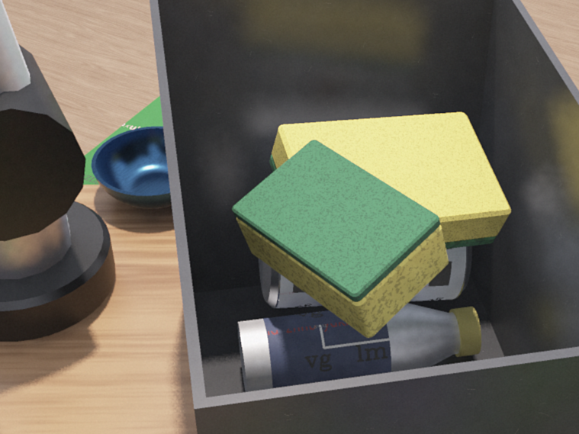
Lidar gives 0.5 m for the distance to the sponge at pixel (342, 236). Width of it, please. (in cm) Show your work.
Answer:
Distance from the camera = 50.0 cm (your figure)
Endpoints: (301, 288), (380, 180)
Size in pixels = √((380 - 301)² + (288 - 180)²) = 134 px
Focal length ≈ 1070 px
True size = distance from the camera · size in pixels / focal length = 50.0 · 134 / 1070 = 6.3 cm
